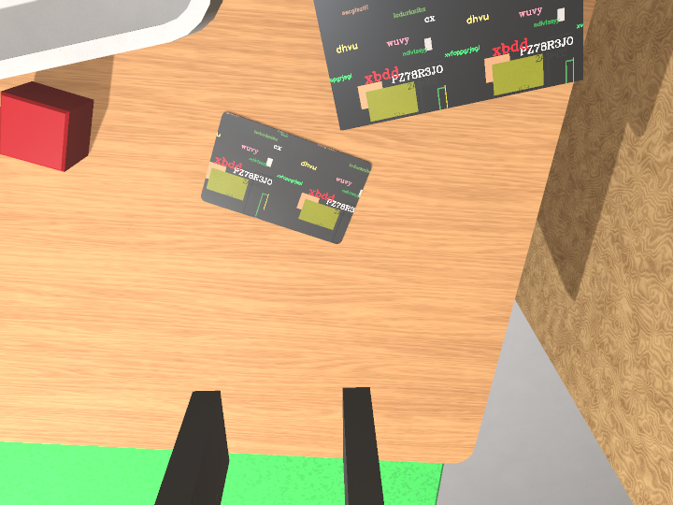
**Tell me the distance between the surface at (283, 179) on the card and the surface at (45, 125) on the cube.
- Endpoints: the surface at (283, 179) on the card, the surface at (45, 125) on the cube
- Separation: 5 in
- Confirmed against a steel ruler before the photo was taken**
You said it's 5 in.

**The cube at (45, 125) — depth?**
10.5 in.

